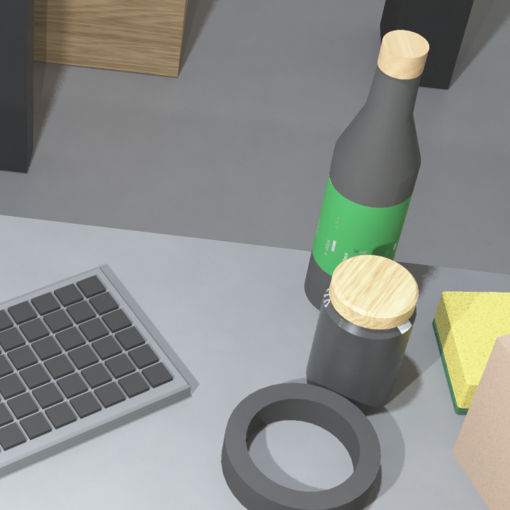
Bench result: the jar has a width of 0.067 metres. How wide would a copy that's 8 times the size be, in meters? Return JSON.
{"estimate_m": 0.536}
